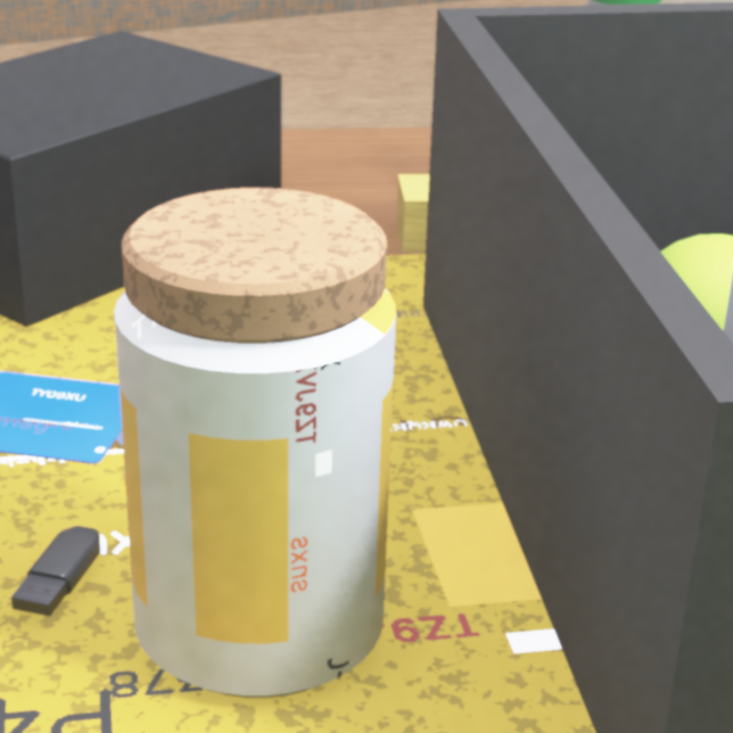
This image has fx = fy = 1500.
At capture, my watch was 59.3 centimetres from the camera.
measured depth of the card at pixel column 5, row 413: 52.1 centimetres
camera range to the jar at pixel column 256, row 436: 34.8 centimetres
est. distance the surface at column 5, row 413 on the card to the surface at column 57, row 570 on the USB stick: 11 centimetres
